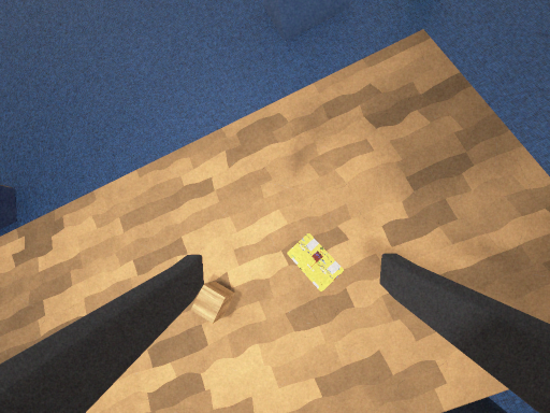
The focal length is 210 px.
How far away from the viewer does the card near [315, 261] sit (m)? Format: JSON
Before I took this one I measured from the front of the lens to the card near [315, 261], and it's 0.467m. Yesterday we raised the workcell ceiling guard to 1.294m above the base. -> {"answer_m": 0.467}
